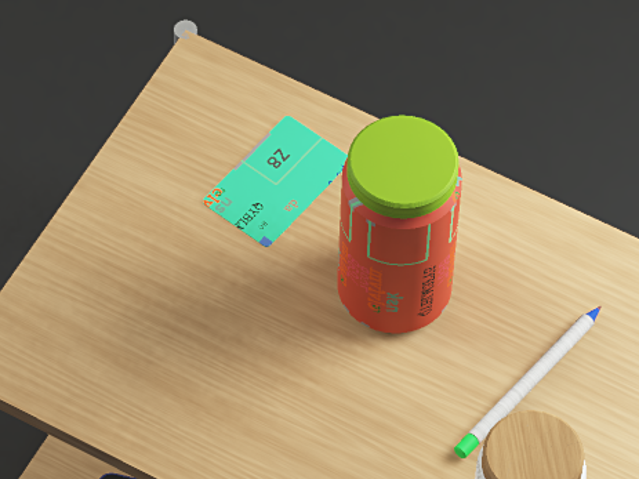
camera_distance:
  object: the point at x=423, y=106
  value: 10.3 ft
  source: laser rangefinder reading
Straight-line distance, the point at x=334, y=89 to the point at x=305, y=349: 1.8 ft.
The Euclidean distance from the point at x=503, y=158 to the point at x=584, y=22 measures 0.5 ft.
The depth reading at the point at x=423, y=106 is 10.3 ft.
